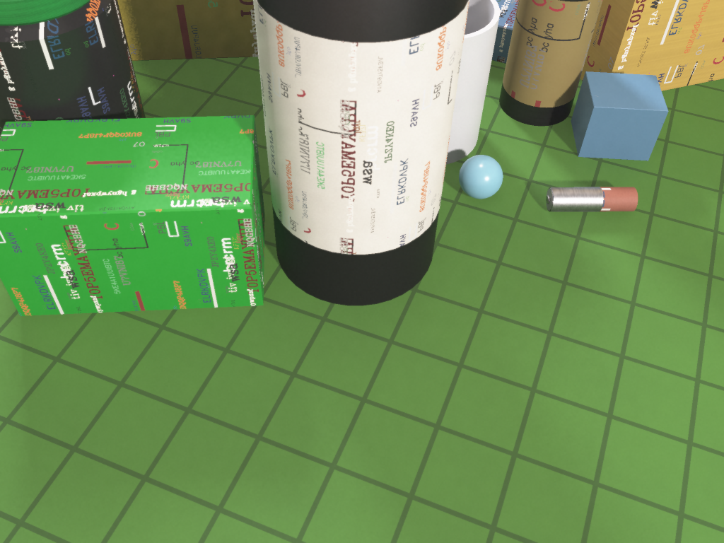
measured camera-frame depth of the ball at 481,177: 42.7 cm
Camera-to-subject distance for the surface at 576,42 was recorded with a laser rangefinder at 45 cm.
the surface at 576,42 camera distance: 45 cm
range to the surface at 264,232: 42.5 cm
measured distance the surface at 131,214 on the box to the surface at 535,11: 26.5 cm
